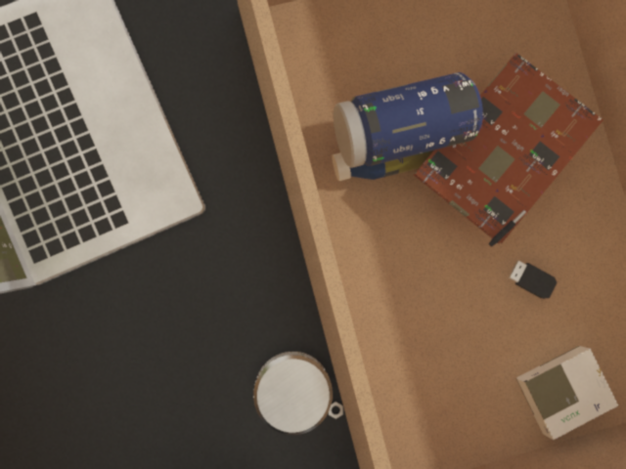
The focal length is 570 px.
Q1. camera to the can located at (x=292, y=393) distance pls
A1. The can located at (x=292, y=393) sits about 60.6 centimetres away.

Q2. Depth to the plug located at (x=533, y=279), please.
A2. It's roughly 65.3 centimetres from the lens.

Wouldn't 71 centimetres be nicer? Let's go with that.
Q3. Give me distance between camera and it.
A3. Roughly 65.3 centimetres from the viewpoint.

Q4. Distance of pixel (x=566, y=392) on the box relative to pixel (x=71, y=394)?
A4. That's roughly 54.8 centimetres.

